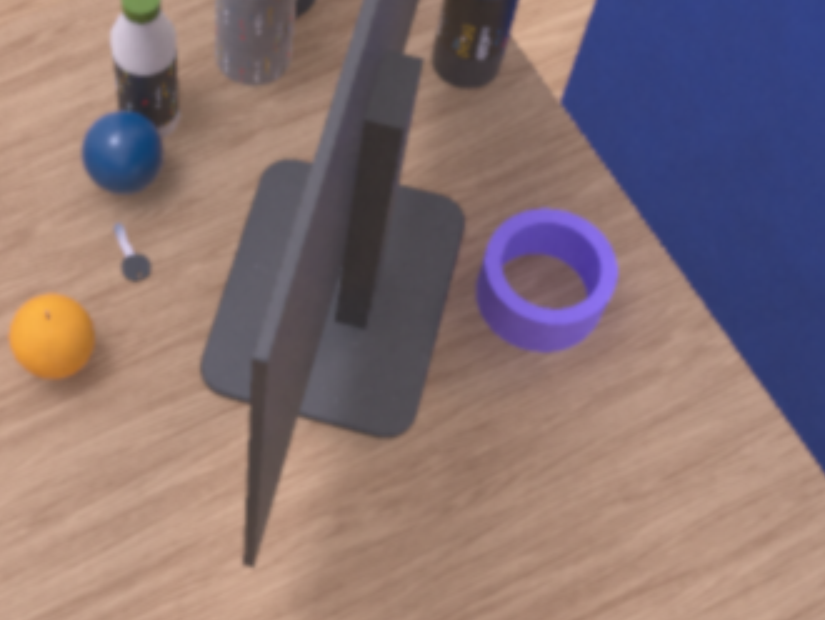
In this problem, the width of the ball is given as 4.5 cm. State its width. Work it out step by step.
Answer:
True size ≈ 4.5 cm, as given
There's nothing to calculate: the width is 4.5 cm.
